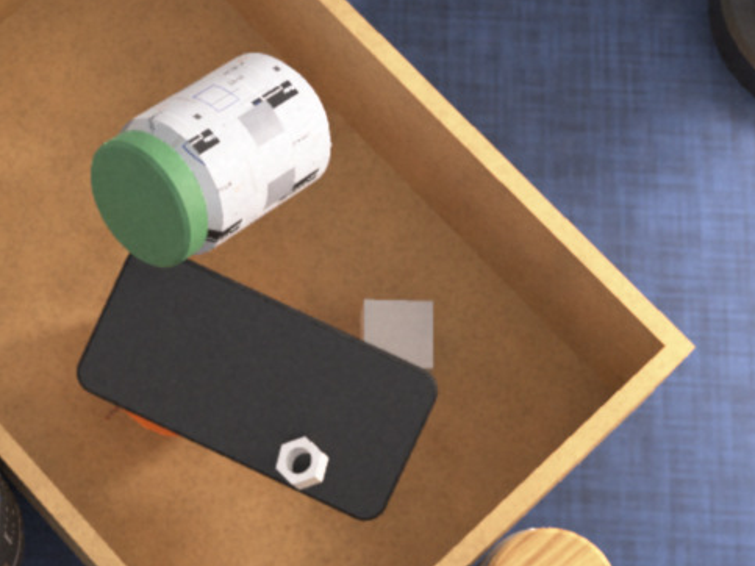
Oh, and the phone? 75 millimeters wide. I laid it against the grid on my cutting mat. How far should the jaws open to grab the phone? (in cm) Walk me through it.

Physical size ~ 7.5 cm (your figure)
So the width is 7.5 cm.
